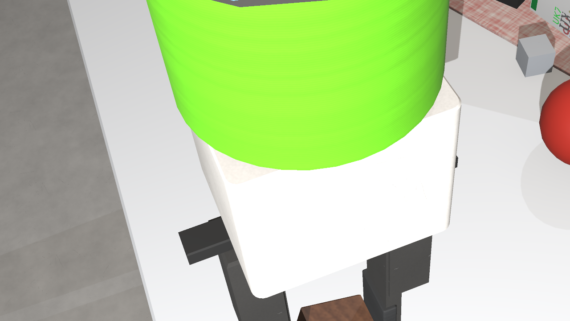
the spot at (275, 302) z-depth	29 centimeters.
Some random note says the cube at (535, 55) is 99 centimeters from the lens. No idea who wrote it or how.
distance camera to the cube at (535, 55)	60 centimeters.
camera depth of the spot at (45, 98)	169 centimeters.
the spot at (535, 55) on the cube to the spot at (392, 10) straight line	46 centimeters.
